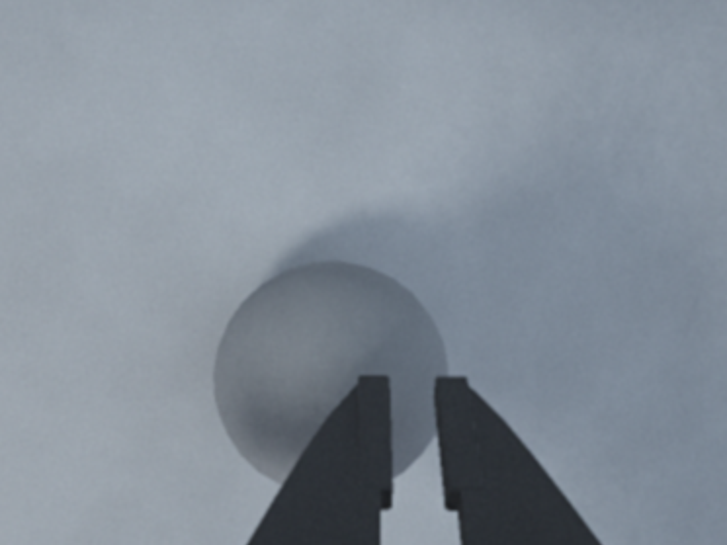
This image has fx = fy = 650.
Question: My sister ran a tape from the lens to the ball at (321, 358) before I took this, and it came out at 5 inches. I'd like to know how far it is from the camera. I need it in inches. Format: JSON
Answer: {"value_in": 5}

